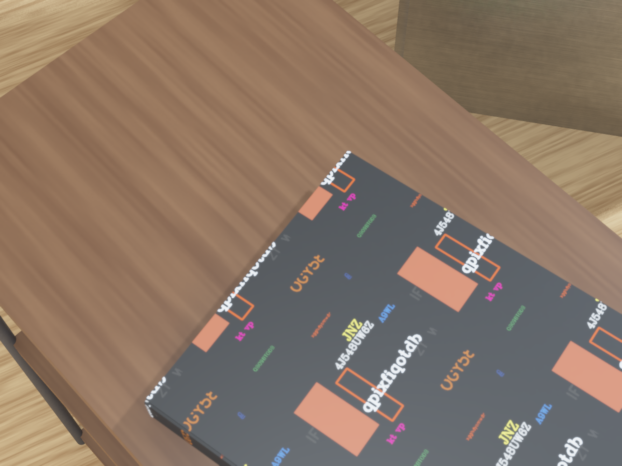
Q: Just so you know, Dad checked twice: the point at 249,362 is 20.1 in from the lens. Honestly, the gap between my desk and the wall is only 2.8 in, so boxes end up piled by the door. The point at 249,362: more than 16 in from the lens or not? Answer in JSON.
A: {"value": true}
